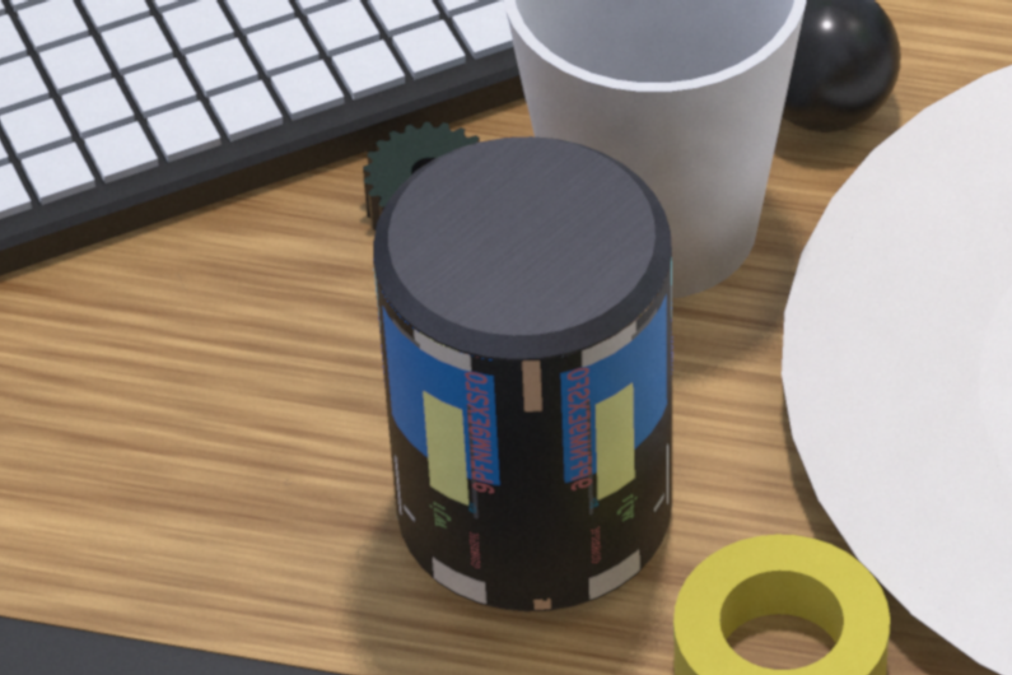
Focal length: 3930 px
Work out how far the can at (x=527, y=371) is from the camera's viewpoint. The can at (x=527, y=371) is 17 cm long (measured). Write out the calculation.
True size ≈ 17.0 cm, as given
Edges: (521, 136), (524, 610)
Apparent size = sqrt((524 - 521)^2 + (610 - 136)^2) = 474 px
Distance = focal length * true size / apparent size = 3930 * 17.0 / 474 = 140.9 cm
